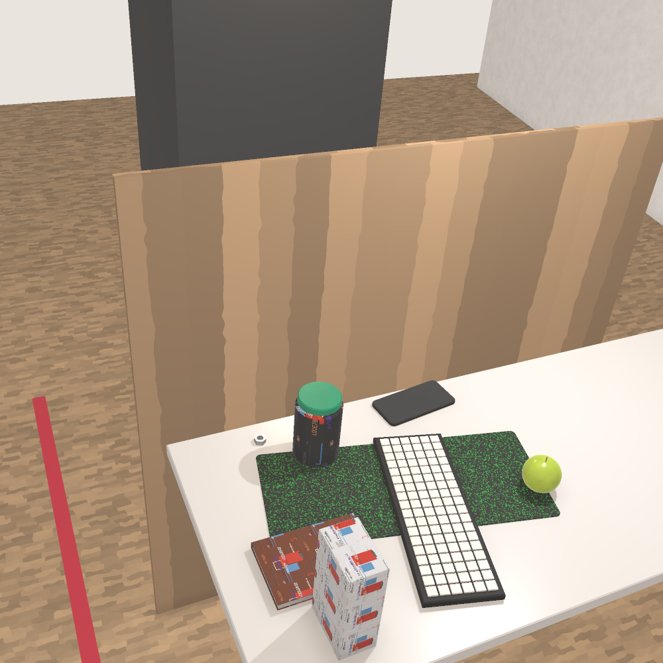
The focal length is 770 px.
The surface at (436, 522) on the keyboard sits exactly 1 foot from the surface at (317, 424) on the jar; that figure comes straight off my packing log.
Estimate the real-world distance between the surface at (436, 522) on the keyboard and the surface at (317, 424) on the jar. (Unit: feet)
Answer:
1 foot
